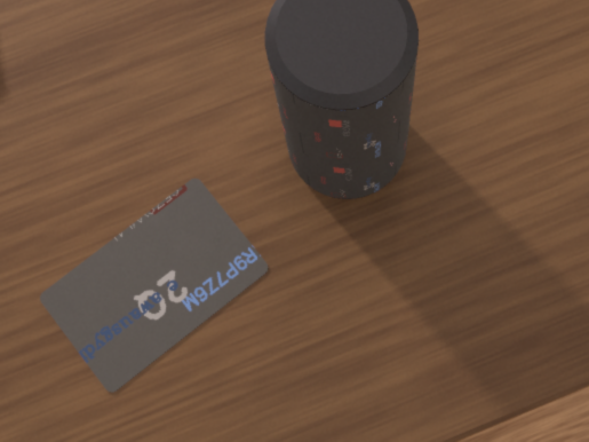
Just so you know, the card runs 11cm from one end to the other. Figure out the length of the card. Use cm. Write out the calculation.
Actual span ≈ 11.0 cm, as given
So the length is 11.0 cm.
